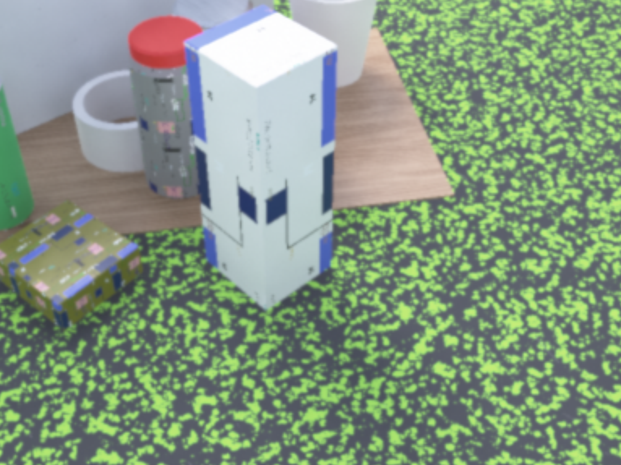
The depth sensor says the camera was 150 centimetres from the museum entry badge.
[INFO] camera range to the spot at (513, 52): 93 centimetres
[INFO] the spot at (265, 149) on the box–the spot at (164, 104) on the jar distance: 15.1 centimetres
